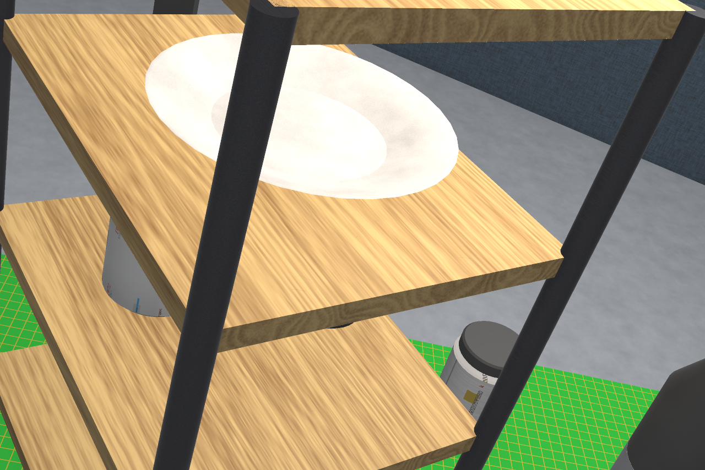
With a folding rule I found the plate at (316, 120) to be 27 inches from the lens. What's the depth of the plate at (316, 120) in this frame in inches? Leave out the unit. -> 27
